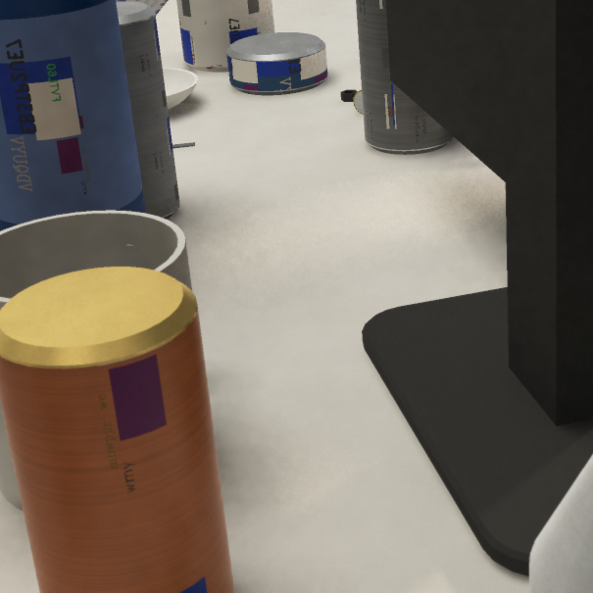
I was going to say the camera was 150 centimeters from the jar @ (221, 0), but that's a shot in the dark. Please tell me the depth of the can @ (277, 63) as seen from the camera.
102 centimeters
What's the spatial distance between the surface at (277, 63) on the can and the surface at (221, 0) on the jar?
10 centimeters
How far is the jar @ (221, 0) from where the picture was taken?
108 centimeters
